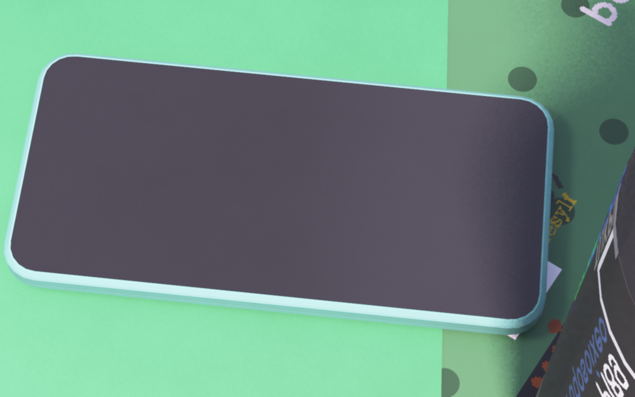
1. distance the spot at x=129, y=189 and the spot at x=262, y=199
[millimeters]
I get 37 millimetres.
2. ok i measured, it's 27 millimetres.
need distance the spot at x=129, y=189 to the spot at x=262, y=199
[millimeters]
Straight line: 27 millimetres.
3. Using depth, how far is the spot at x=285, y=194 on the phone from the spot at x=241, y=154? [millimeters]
Straight line: 13 millimetres.
